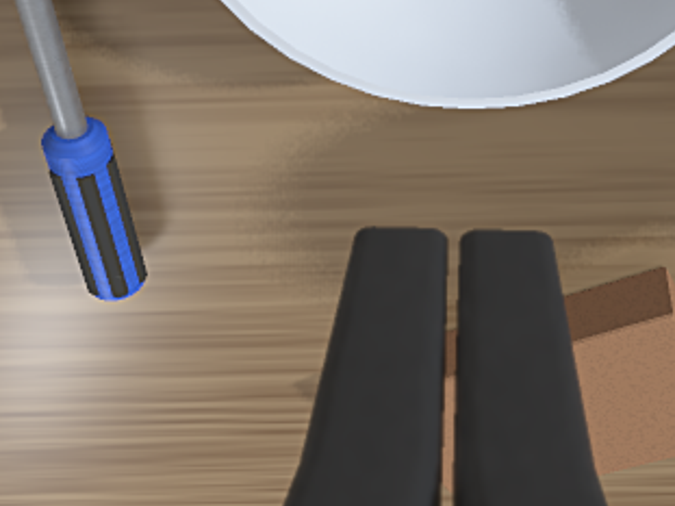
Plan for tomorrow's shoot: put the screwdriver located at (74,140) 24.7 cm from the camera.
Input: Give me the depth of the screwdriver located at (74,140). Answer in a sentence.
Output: The camera sees the screwdriver located at (74,140) at a depth of 32.6 cm.
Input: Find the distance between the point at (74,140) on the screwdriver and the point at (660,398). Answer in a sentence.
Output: A straight line from the point at (74,140) on the screwdriver to the point at (660,398) would be 20.2 cm long.
